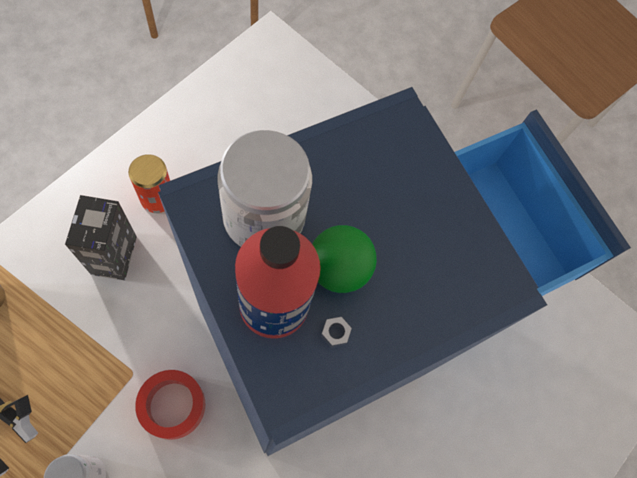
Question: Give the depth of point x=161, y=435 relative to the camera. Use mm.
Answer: The camera is 1001 millimeters from point x=161, y=435.

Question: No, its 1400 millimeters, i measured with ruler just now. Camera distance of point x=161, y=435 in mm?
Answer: It's 1400 millimeters.

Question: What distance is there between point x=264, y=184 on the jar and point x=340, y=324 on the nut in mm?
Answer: It comes to 229 millimeters.

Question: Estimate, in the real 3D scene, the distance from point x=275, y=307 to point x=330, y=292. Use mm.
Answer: I get 201 millimeters.

